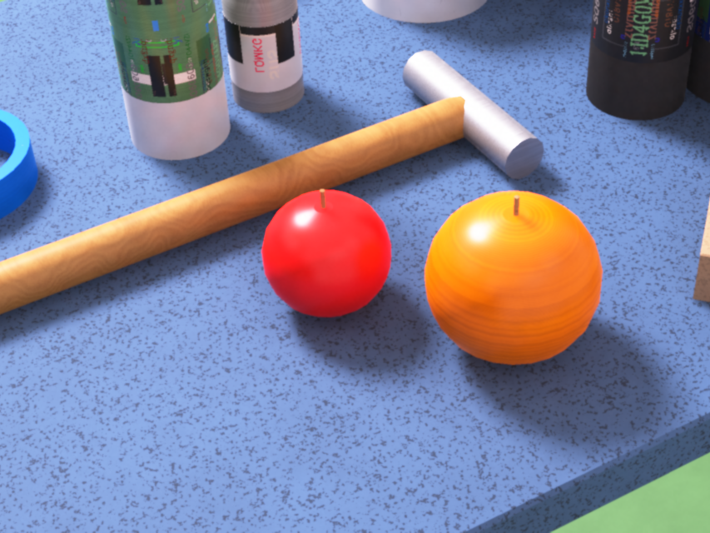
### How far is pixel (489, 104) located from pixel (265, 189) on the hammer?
roughly 143mm

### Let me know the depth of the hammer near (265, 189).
roughly 722mm

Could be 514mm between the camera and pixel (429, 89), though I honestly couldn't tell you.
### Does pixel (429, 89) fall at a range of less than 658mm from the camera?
no

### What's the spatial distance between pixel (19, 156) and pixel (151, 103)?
roughly 80mm

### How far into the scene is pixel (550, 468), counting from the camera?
roughly 592mm

